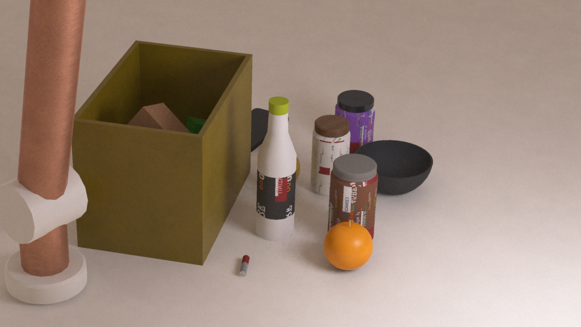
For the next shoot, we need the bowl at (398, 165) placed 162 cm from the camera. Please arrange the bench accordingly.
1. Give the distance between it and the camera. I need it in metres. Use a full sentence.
The z-distance from the camera to the bowl at (398, 165) is 2.17 m.
